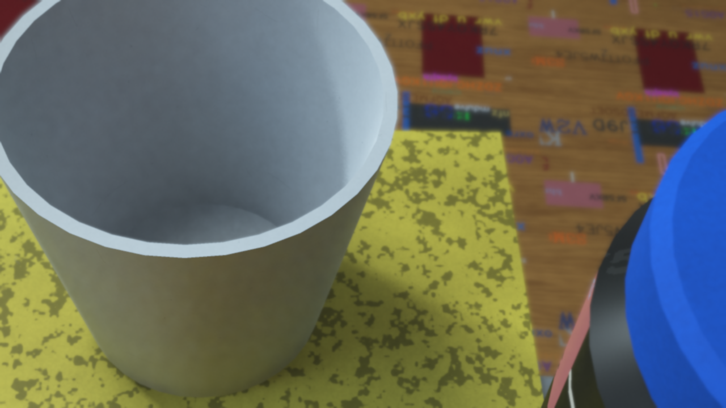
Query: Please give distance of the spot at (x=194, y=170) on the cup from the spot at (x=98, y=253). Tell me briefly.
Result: Looks like 9 cm.
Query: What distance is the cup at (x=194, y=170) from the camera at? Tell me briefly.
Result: Around 30.6 cm.
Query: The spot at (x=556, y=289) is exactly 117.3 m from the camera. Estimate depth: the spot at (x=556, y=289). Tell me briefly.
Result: That 117.3 m doesn't fit this picture. I'd estimate 117.3 cm.
